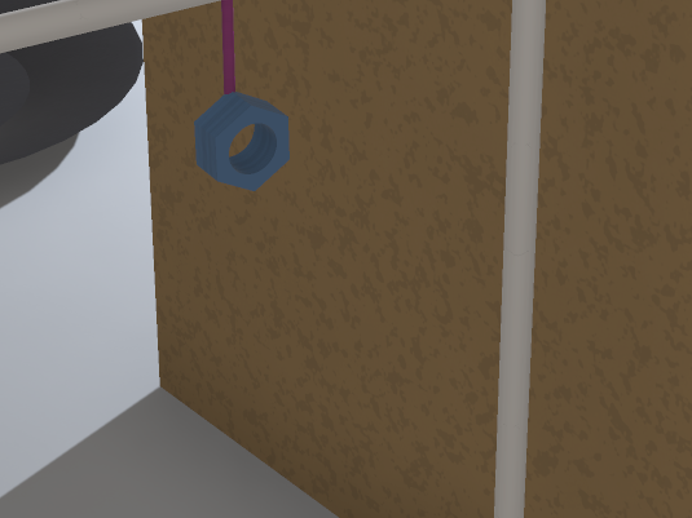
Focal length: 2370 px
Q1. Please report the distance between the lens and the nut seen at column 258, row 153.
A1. 18 in.

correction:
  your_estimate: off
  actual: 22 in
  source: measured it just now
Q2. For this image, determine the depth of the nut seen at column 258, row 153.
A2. 22 in.

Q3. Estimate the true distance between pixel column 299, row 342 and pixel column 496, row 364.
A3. 4.2 in.

